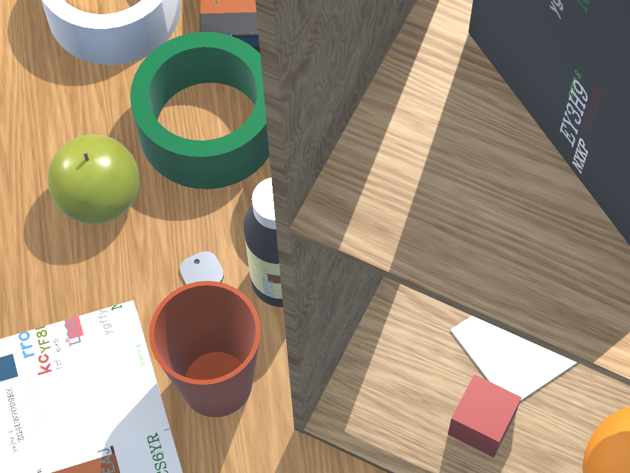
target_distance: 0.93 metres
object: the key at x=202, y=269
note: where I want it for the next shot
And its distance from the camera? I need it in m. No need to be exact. Roughly 0.99 metres
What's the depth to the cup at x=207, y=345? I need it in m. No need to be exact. Roughly 0.96 metres
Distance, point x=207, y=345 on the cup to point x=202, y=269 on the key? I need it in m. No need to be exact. Roughly 0.06 metres
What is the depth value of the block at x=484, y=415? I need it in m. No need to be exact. Roughly 0.91 metres
